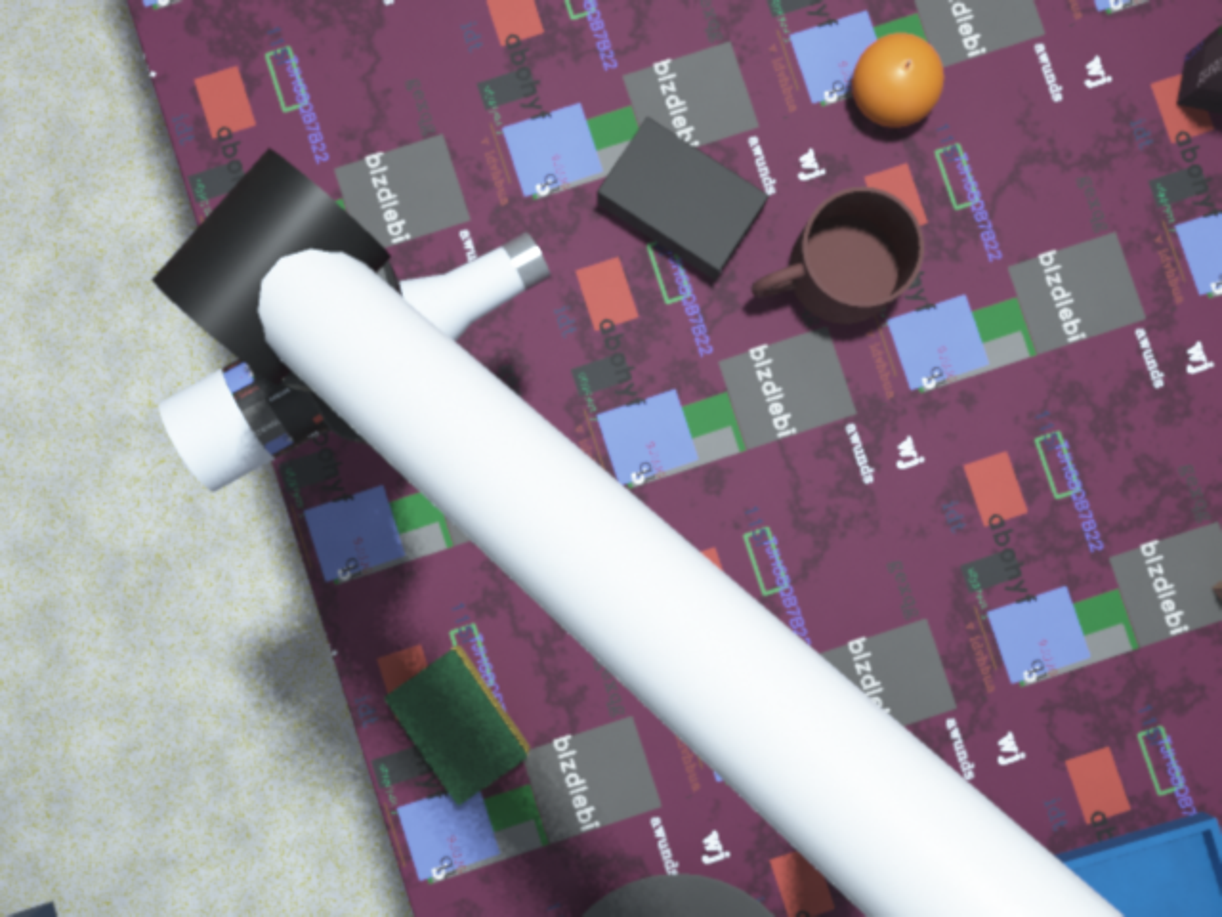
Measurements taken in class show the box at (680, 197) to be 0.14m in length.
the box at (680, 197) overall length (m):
0.14
